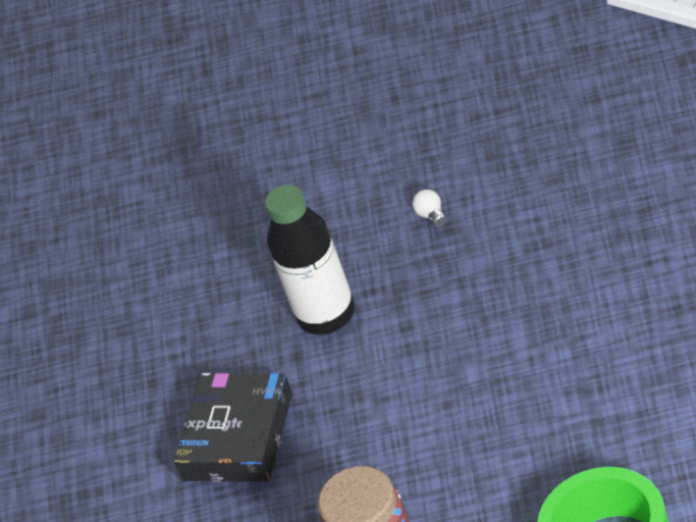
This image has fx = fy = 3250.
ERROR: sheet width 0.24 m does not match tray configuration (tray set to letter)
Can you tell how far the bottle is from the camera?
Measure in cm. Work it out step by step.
Real size ≈ 4.8 cm
Endpoints: (278, 269), (334, 248)
Apparent size = sqrt((334 - 278)^2 + (269 - 248)^2) = 60 px
Distance from the camera = focal length * real size / apparent size = 3250 * 4.8 / 60 = 260.0 cm
